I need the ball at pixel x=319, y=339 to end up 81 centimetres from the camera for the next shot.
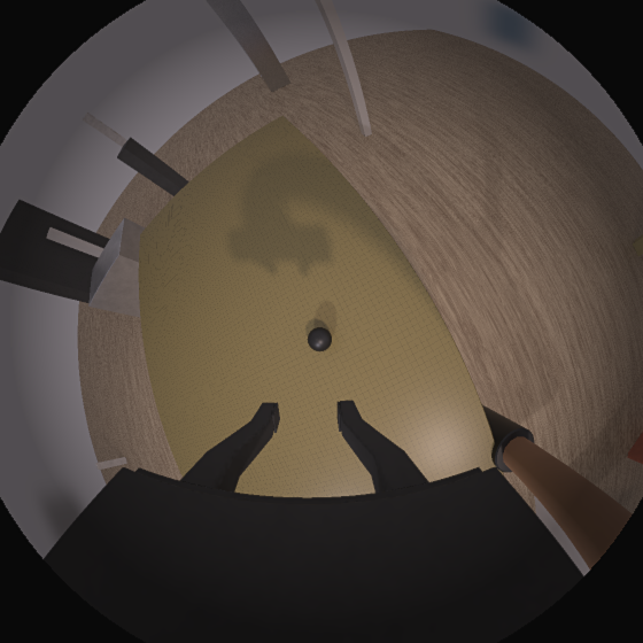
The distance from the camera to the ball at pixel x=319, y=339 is 37.3 centimetres.
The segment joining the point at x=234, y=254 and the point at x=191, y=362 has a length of 29.6 centimetres.
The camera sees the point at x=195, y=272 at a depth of 55.5 centimetres.
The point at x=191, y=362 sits 51.3 centimetres from the camera.
